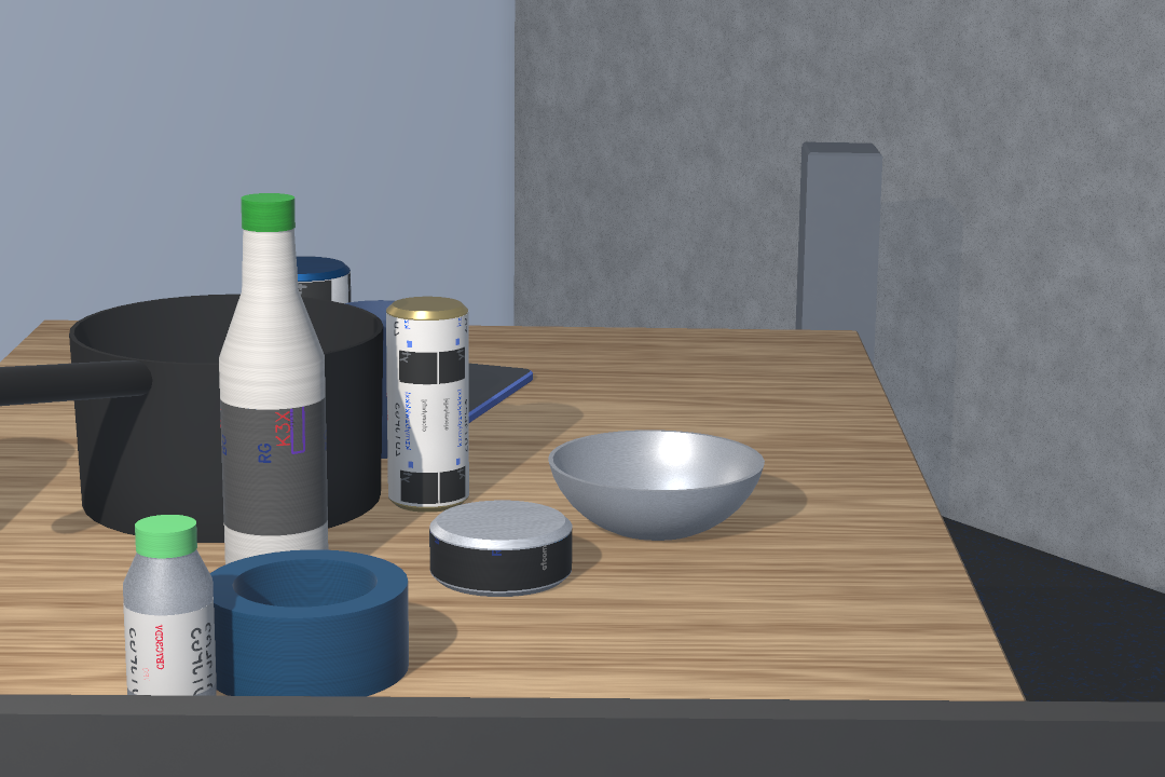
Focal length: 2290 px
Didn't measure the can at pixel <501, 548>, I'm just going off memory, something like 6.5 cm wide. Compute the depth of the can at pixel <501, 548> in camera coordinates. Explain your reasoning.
Actual size: about 8.3 cm
Opposite edges: (429, 548), (571, 548)
Size in the image = 571 - 429 = 142 px
Depth = focal length * actual size / size in the image = 2290 * 8.3 / 142 = 133.9 cm
